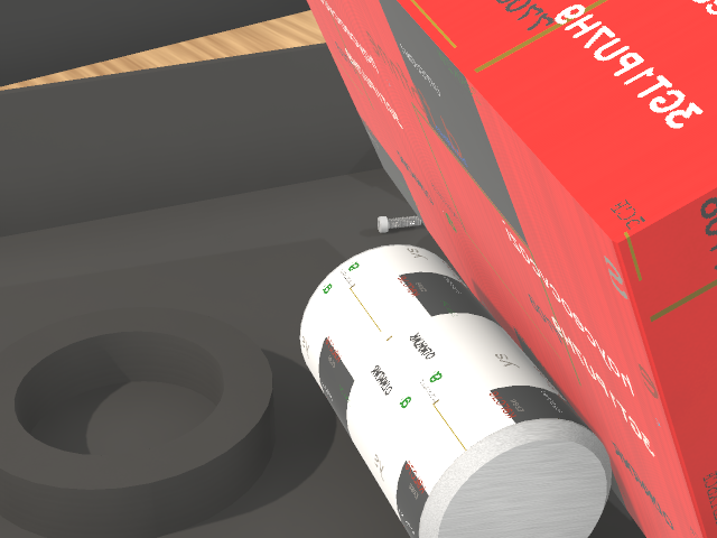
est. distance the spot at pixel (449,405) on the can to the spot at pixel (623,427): 6.4 cm.
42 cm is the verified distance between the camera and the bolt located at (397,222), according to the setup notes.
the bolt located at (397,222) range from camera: 42 cm.
